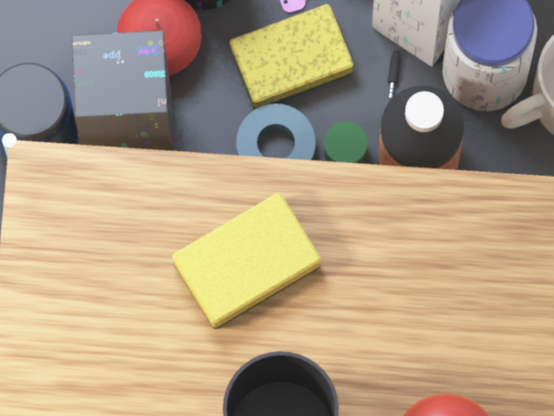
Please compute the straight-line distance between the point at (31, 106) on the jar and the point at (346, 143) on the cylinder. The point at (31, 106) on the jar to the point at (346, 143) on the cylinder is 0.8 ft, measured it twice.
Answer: Straight-line distance, the point at (31, 106) on the jar to the point at (346, 143) on the cylinder: 0.8 ft.
